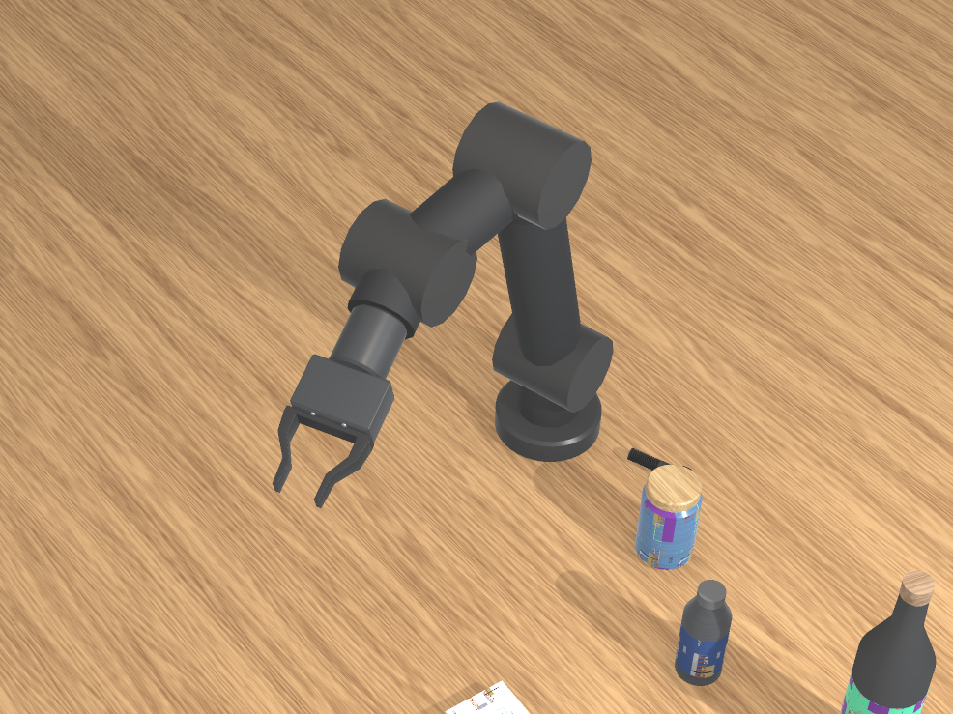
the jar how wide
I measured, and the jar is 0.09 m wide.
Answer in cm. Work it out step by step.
Real span ≈ 9.0 cm (from the question)
So the width is 9.0 cm.
